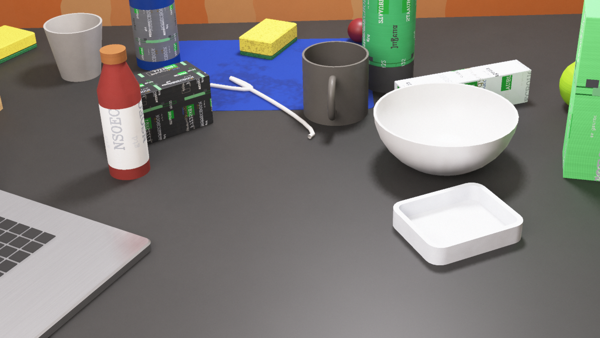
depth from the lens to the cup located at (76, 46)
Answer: 51 inches
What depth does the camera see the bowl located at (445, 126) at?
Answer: 44.9 inches
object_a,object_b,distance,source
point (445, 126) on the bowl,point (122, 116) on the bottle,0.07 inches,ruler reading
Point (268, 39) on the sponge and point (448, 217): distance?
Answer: 20.5 inches
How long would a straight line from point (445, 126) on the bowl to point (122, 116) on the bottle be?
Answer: Roughly 16.3 inches. The 0.07 inches figure must have the wrong number or unit.
